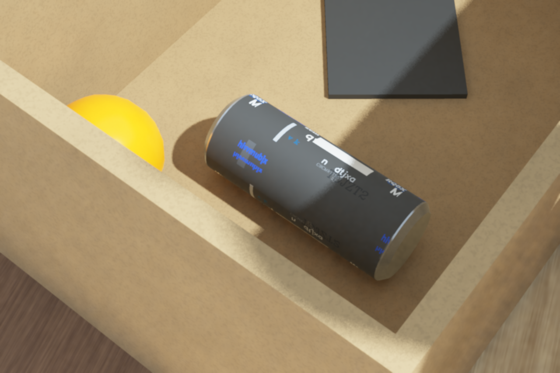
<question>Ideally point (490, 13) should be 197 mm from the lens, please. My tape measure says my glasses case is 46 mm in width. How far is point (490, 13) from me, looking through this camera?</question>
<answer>659 mm.</answer>
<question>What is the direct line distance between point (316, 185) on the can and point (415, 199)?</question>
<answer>56 mm.</answer>
